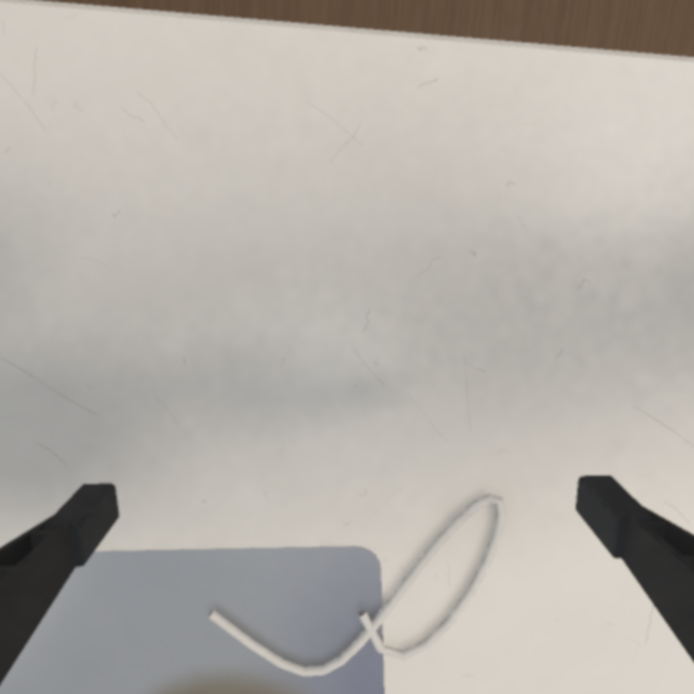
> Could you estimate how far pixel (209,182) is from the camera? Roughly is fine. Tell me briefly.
8 in, roughly.
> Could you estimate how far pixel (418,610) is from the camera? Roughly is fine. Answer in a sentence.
That's 9 in.
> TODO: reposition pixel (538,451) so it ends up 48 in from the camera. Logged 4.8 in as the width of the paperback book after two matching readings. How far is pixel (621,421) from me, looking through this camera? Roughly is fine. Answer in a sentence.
I'd estimate 9 in.
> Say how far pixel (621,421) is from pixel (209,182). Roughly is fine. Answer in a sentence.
It comes to 7 in.
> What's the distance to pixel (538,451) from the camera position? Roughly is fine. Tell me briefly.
Close to 9 in.
